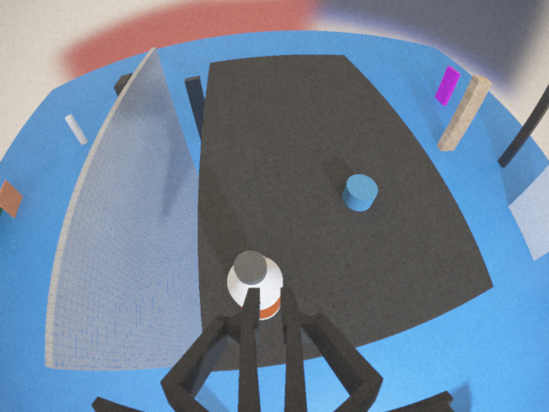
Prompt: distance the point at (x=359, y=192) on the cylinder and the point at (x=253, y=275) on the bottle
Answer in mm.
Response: It's about 288 millimeters.

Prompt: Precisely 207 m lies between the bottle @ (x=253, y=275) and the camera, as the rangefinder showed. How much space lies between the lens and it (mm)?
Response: I think there's been a mix-up: it looks like 207 millimeters, not 207 m.

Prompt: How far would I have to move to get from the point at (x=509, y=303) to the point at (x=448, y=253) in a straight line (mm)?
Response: ~1716 millimeters

